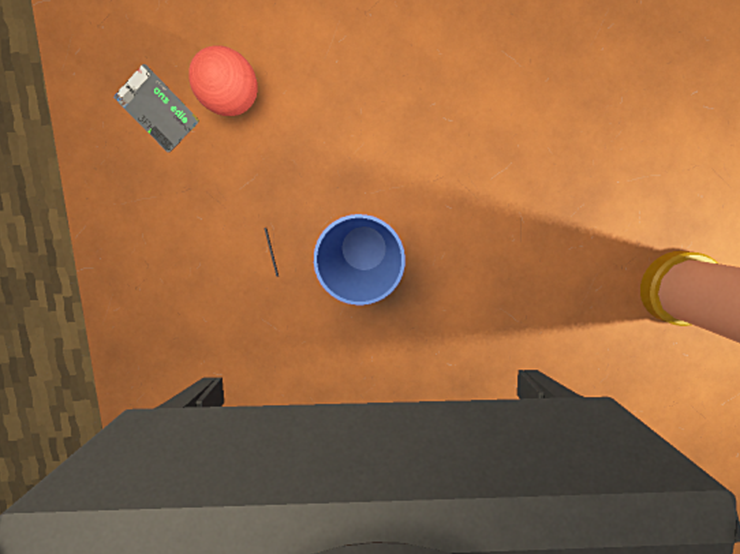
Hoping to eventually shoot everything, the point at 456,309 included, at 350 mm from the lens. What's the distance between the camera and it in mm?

453 mm.

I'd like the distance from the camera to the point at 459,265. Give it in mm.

It's roughly 443 mm from the lens.

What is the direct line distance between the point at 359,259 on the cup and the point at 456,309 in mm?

Roughly 136 mm.

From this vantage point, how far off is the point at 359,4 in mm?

Its depth is about 393 mm.

